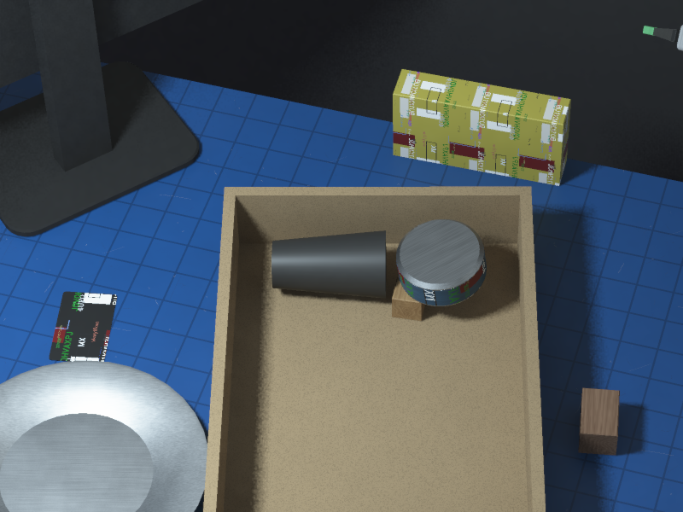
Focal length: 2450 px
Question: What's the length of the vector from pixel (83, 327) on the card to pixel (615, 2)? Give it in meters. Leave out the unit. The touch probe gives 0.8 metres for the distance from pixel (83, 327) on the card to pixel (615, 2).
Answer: 0.8

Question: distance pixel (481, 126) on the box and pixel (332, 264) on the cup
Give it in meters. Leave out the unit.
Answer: 0.23

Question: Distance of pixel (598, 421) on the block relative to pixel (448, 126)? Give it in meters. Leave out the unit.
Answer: 0.38

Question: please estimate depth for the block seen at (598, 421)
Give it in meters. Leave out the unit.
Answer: 2.27

